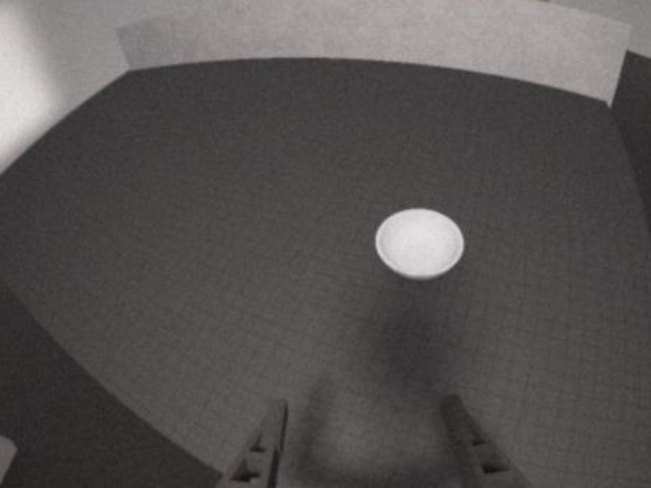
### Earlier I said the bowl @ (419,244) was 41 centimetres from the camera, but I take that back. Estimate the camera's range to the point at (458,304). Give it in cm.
31.8 centimetres.

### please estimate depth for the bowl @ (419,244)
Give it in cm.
36.7 centimetres.

